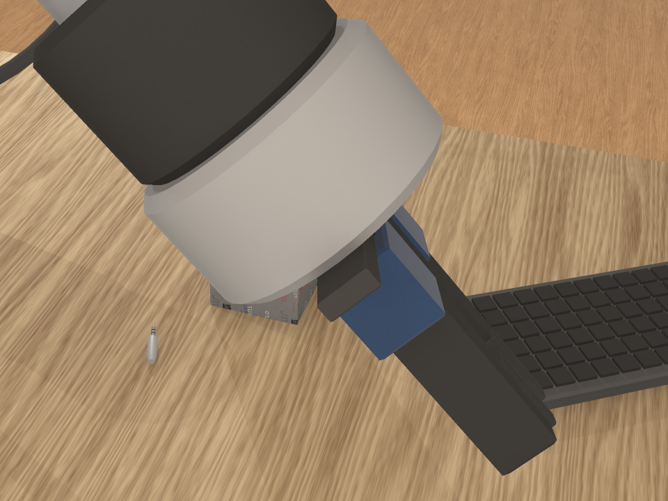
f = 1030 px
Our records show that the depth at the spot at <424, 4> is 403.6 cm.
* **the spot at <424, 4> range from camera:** 403.6 cm
